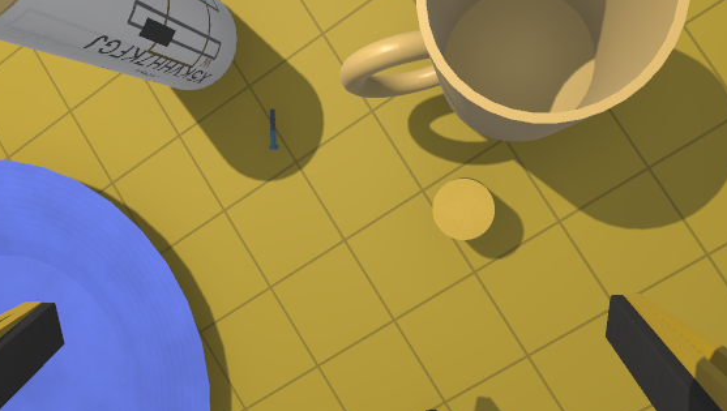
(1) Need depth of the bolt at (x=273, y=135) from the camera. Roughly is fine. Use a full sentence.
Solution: The camera sees the bolt at (x=273, y=135) at a depth of 27 cm.
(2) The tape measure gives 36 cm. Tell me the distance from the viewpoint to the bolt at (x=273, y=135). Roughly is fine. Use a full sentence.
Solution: The distance from the camera to the bolt at (x=273, y=135) is 36 cm.
